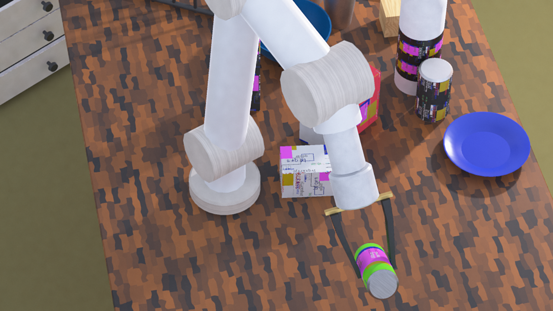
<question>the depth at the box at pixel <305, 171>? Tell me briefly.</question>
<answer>The camera sees the box at pixel <305, 171> at a depth of 10.3ft.</answer>
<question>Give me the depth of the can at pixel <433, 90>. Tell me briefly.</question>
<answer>The can at pixel <433, 90> sits 10.6ft from the camera.</answer>
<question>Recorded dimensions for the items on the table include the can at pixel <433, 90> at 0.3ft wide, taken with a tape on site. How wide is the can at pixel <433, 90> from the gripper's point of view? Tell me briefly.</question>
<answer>The width across the can at pixel <433, 90> works out to 0.3ft.</answer>
